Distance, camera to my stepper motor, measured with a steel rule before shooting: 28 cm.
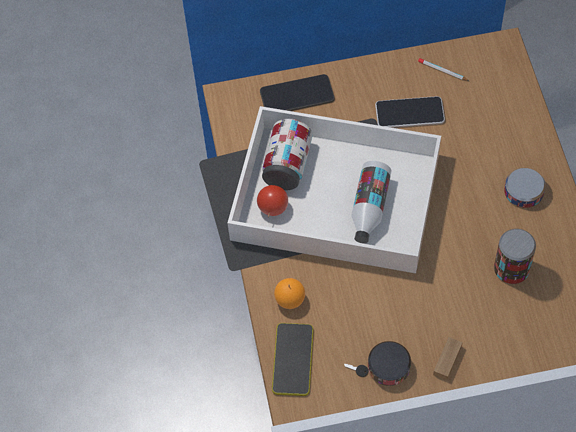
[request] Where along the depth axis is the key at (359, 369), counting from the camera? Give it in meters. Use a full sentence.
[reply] The key at (359, 369) is at a depth of 2.67 meters.
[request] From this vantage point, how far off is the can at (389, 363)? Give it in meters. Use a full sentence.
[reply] The can at (389, 363) has a depth from the camera of 2.65 meters.
